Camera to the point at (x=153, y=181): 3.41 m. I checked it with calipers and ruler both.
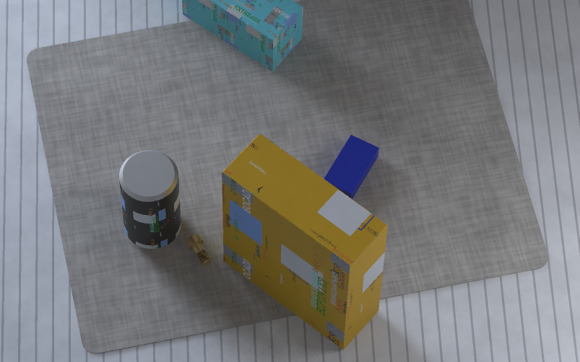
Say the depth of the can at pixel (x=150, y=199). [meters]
That's 3.4 m.

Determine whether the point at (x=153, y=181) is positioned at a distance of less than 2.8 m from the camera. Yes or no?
No

